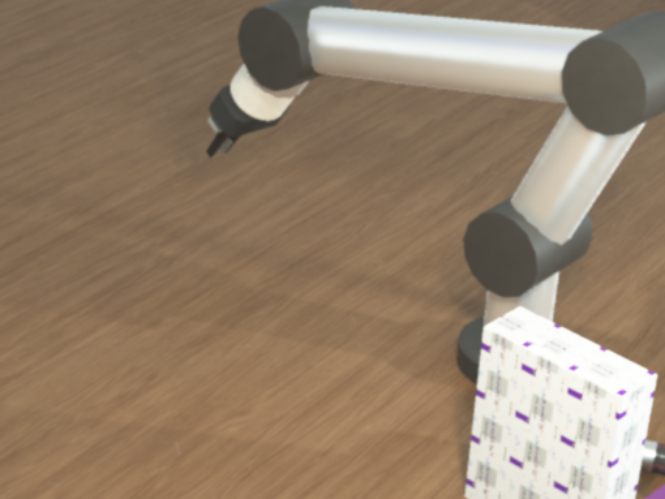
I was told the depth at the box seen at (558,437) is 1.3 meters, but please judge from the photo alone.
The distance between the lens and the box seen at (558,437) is 1.58 meters.
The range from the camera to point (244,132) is 2.06 meters.
